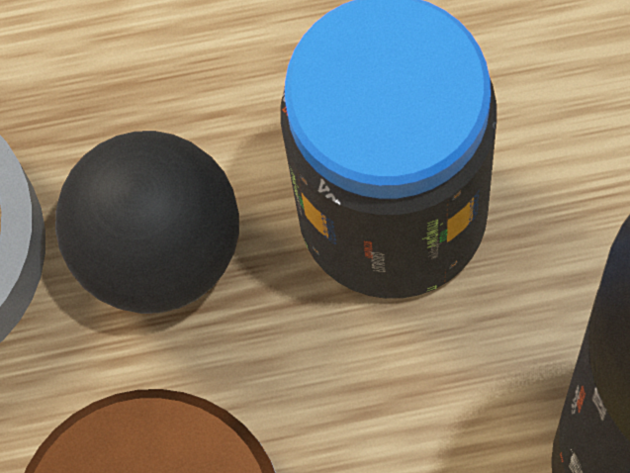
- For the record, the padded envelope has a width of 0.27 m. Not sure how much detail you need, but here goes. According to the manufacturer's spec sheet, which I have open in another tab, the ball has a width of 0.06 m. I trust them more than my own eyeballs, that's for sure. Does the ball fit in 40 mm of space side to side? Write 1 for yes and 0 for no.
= 0
